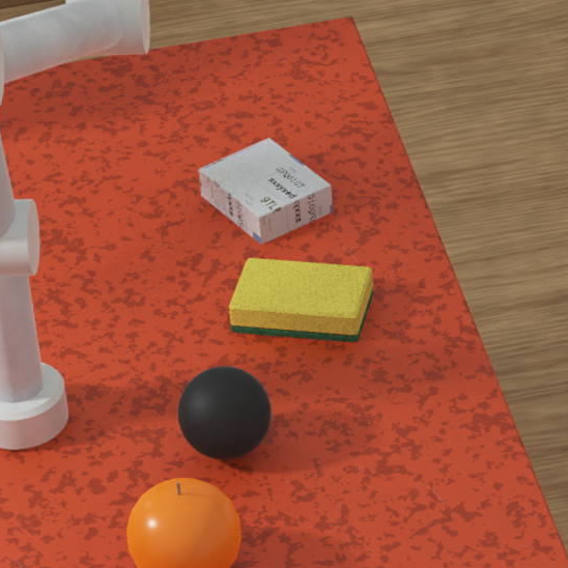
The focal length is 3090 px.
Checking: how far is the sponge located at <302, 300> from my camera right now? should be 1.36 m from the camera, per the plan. 2.3 m
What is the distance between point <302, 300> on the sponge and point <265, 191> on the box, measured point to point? 0.14 m
